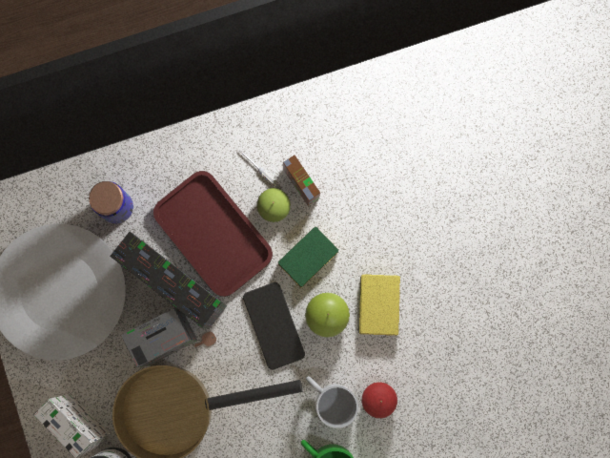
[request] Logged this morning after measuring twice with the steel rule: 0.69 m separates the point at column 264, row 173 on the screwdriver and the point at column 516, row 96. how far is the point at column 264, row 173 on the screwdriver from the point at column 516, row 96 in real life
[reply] 0.69 m
